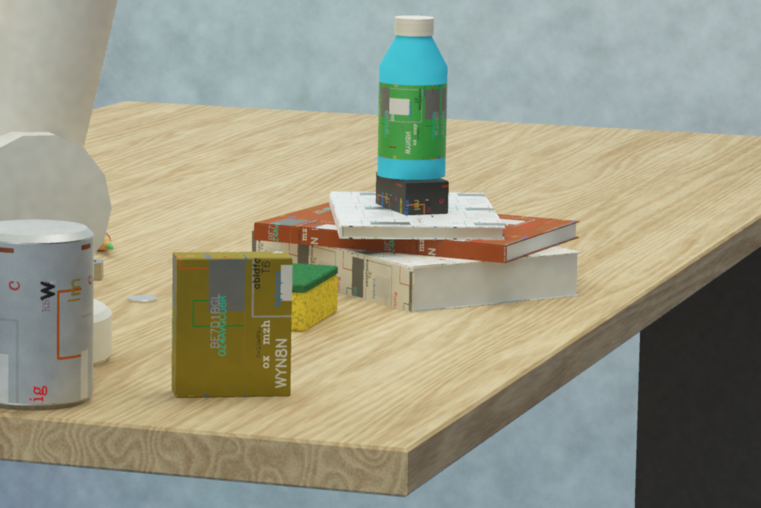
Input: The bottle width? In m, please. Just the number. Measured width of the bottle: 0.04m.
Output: 0.04
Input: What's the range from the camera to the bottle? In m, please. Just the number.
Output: 1.98
